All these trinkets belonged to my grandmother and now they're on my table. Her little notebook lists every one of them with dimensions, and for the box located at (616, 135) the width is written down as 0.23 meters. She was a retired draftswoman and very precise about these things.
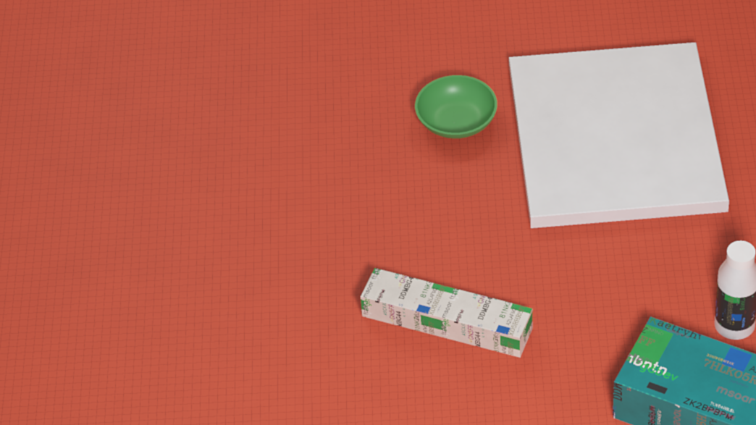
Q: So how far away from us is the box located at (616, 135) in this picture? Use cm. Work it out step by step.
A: True span ≈ 23.0 cm, as given
Edge pixels: (519, 142), (712, 126)
Span in pixels = sqrt((712 - 519)^2 + (142 - 126)^2) = 194 px
Focal length ≈ 2390 px
Depth = focal length * true span / span in pixels = 2390 * 23.0 / 194 = 283.4 cm
